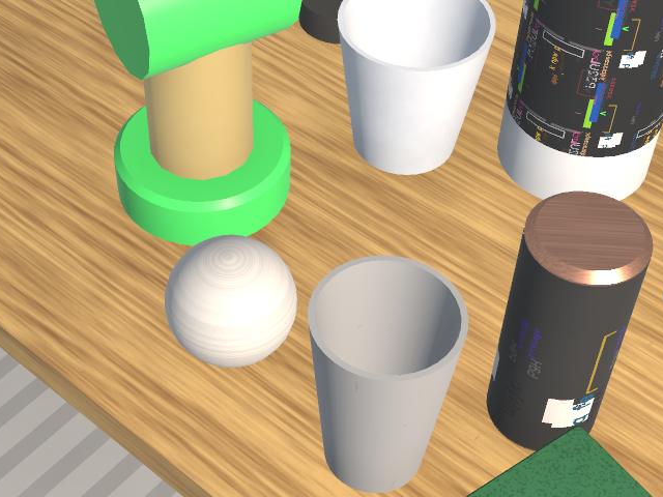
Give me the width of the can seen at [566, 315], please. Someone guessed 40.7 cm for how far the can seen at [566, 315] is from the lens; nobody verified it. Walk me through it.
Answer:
Distance from the camera ≈ 55.1 cm
Endpoints: (507, 302), (621, 340)
Apparent span = √((621 − 507)² + (340 − 302)²) = 120 px
Focal length ≈ 1260 px
Real span = distance from the camera × apparent span ÷ focal length = 55.1 × 120 ÷ 1260 = 5.2 cm
